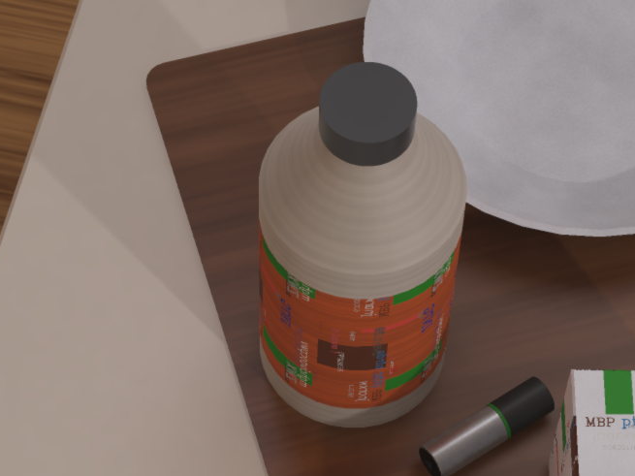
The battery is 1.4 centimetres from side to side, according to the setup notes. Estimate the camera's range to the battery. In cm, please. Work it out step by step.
Actual size ≈ 1.4 cm (as stated)
Edge pixels: (476, 411), (497, 445)
Size in the image = √((497 − 476)² + (445 − 411)²) = 40 px
Focal length ≈ 2340 px
Distance from the camera = focal length × actual size / size in the image = 2340 × 1.4 / 40 = 81.9 cm
